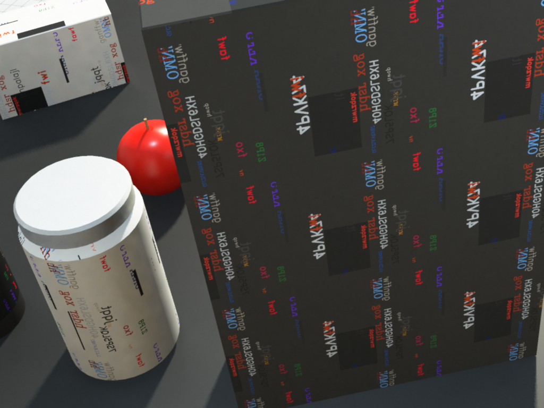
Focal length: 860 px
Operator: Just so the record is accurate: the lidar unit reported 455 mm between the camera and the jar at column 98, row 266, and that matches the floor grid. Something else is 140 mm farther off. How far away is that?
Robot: 595 mm
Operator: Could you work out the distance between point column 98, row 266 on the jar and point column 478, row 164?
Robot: ~203 mm
